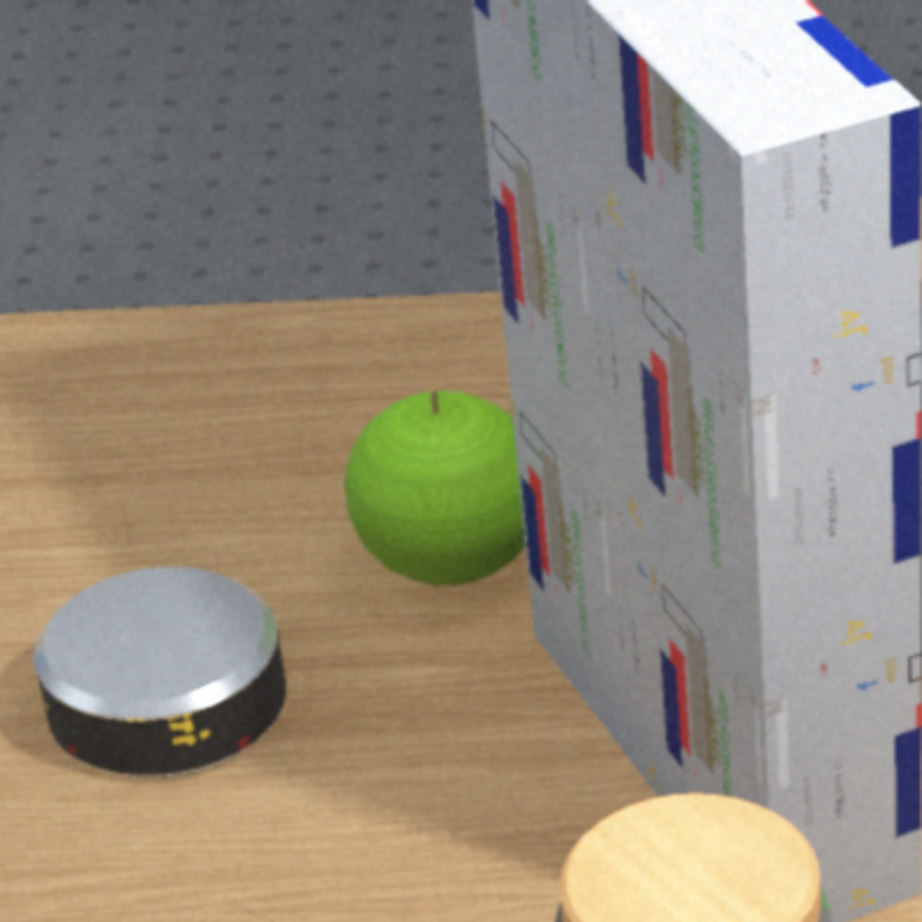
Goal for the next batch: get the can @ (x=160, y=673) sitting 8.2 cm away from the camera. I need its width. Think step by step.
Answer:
Depth ≈ 119.3 cm
Edge pixels: (43, 696), (281, 648)
Size in pixels = √((281 - 43)² + (696 - 648)²) = 243 px
Focal length ≈ 3410 px
Physical size = depth × size in pixels / focal length = 119.3 × 243 / 3410 = 8.5 cm
